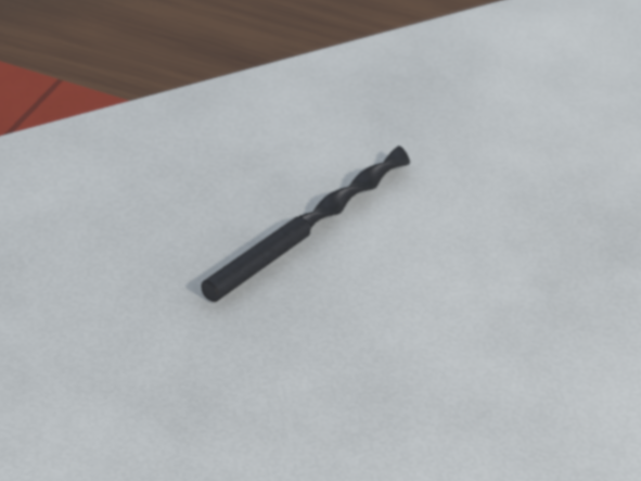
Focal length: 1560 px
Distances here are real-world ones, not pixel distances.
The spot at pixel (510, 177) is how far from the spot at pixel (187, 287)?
about 72 millimetres
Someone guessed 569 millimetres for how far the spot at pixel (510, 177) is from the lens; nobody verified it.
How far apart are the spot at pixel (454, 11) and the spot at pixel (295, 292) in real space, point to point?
about 123 millimetres
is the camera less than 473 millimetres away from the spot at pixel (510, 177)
yes
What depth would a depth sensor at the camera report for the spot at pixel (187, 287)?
about 270 millimetres
